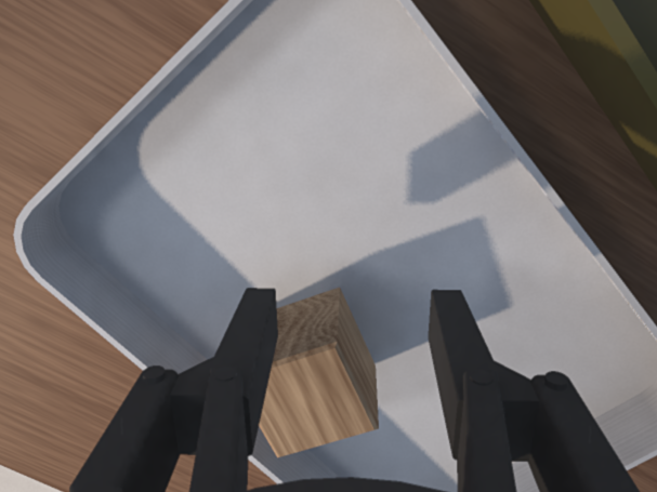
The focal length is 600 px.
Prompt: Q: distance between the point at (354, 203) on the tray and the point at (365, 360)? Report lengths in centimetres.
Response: 5.3

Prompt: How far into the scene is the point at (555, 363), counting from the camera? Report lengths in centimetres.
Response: 21.2

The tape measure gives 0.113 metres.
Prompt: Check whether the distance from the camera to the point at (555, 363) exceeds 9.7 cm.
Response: yes

